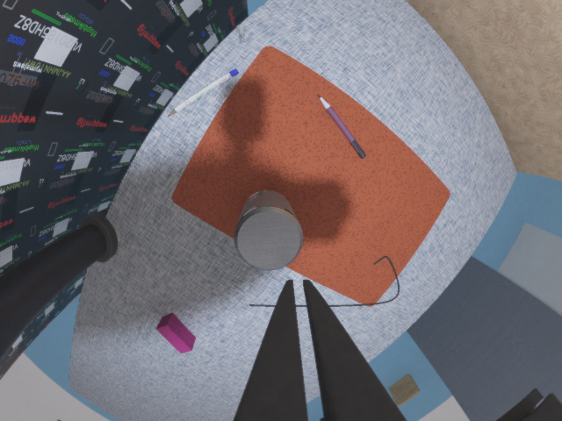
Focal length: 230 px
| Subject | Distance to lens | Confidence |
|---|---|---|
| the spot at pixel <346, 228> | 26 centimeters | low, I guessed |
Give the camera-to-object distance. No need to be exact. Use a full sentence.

In camera coordinates, the spot at pixel <346, 228> has a depth of 36 centimeters.

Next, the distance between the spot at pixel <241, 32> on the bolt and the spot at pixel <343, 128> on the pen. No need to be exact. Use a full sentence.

The vector from the spot at pixel <241, 32> on the bolt to the spot at pixel <343, 128> on the pen has a length of 21 centimeters.

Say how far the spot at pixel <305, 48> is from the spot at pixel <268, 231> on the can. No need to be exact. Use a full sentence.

Between the spot at pixel <268, 231> on the can and the spot at pixel <305, 48>, the distance is 28 centimeters.

